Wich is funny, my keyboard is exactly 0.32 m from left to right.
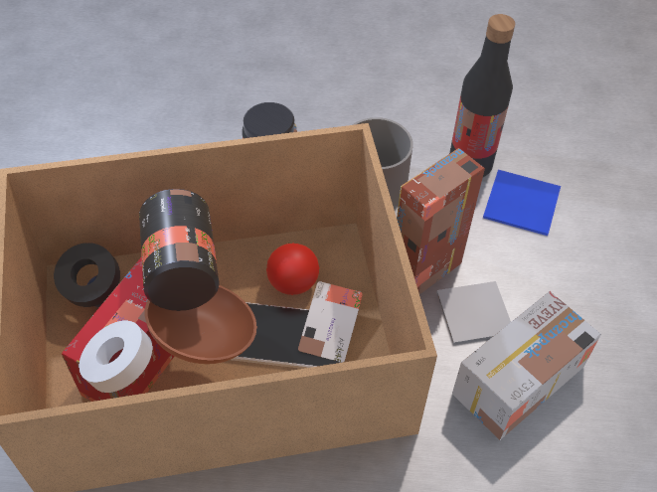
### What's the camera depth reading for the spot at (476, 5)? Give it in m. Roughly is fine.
1.35 m

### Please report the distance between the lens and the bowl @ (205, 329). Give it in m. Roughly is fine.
0.89 m

